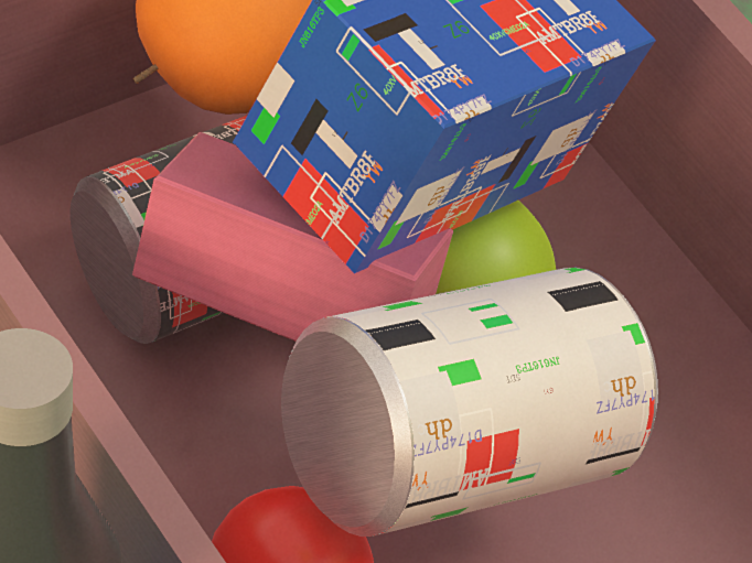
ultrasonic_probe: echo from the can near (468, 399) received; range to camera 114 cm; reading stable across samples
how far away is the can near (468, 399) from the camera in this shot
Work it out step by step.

Depth = 114.0 cm, as given
No estimate is needed, so the answer is 114.0 cm.
